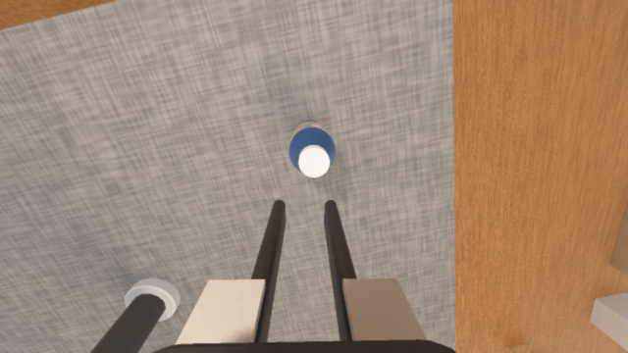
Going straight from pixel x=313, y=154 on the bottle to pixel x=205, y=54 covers 22.3 centimetres.
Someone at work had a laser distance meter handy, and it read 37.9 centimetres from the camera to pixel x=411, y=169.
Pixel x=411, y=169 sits 37.9 centimetres from the camera.
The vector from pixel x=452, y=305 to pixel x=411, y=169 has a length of 33.7 centimetres.
